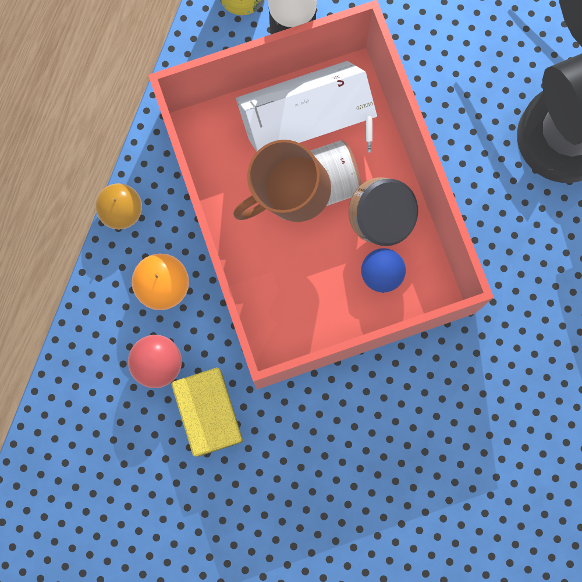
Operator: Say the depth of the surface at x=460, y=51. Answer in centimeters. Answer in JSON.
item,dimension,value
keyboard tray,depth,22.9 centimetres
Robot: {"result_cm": 133.9}
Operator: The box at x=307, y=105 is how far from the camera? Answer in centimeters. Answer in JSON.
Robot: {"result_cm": 121.4}
